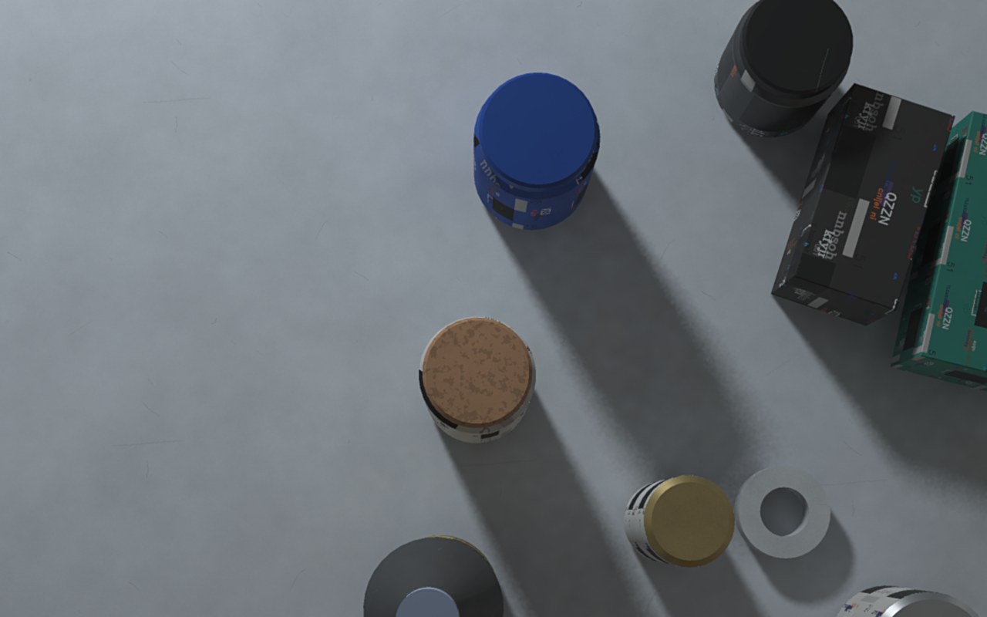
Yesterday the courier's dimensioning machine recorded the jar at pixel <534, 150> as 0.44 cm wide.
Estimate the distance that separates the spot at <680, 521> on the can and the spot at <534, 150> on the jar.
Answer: 23.6 cm
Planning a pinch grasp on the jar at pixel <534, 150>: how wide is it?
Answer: I think there's been a mix-up: it looks like 7.7 cm, not 0.44 cm.
